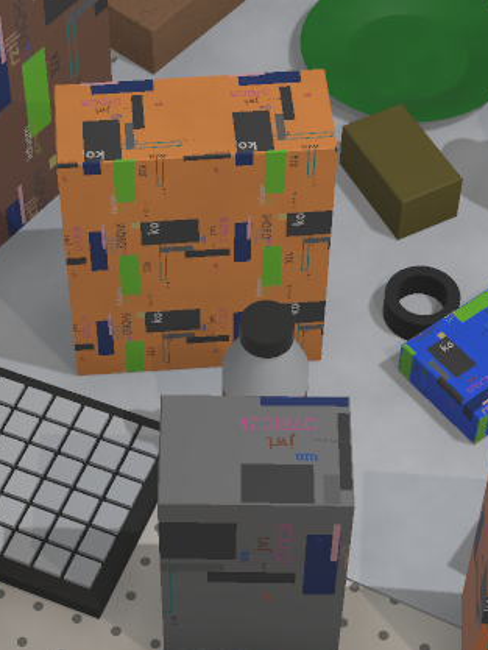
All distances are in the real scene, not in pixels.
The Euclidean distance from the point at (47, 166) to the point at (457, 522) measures 35.6 cm.
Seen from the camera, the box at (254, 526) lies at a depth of 88.2 cm.
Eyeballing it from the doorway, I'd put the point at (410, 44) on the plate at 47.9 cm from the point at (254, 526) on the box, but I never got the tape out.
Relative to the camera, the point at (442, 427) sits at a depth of 109.6 cm.
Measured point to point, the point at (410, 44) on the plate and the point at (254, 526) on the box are 52.2 cm apart.
